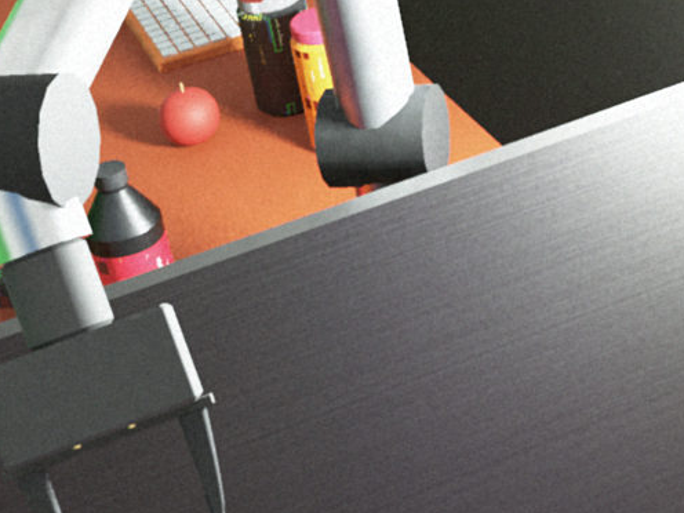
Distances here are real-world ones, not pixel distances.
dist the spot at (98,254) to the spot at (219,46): 0.6m
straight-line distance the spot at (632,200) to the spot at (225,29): 0.93m
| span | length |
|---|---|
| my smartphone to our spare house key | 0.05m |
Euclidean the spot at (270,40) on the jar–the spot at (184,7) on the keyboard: 0.34m
